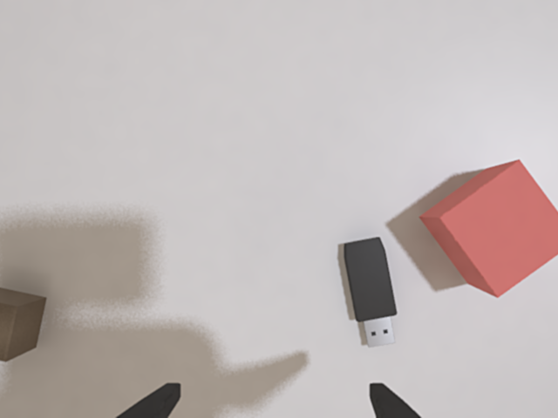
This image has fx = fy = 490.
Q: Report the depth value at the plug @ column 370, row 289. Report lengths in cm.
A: 21
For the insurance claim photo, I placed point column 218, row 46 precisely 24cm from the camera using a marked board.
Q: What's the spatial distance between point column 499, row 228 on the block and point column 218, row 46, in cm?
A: 15.4
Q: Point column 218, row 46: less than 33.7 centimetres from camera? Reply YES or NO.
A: YES
